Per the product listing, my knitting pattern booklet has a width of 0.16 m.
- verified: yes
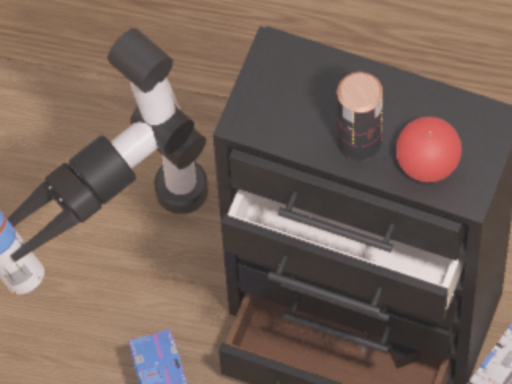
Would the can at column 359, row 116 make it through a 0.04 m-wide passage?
no
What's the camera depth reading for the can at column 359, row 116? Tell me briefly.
It's about 3.36 m away.
